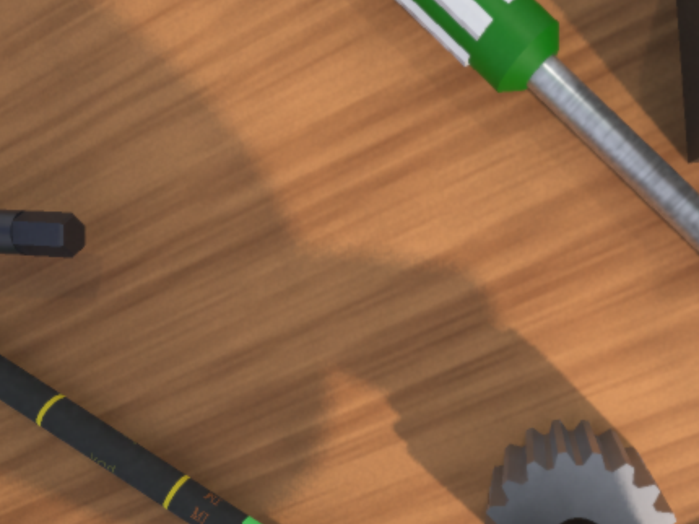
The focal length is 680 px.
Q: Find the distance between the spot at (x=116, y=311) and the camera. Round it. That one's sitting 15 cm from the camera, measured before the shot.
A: 15 cm
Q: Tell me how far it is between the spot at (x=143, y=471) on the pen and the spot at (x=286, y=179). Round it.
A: 7 cm
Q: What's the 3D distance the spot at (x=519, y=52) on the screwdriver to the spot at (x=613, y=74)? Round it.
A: 2 cm
